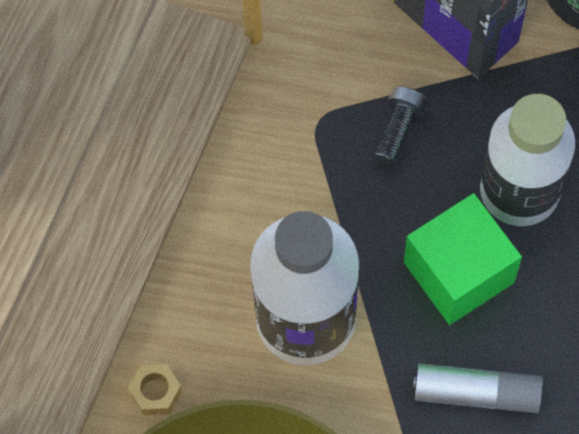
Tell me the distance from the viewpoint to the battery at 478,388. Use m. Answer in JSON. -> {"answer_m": 1.114}
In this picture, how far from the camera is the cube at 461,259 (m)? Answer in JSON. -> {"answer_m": 1.114}
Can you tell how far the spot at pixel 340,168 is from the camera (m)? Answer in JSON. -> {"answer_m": 1.183}
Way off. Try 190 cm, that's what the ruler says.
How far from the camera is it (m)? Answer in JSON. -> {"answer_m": 1.9}
